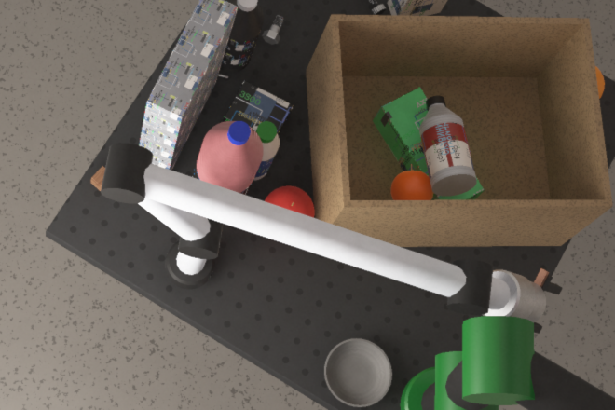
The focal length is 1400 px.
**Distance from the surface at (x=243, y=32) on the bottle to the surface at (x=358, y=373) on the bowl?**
1.8 feet.

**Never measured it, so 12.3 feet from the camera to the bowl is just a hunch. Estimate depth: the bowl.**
7 feet.

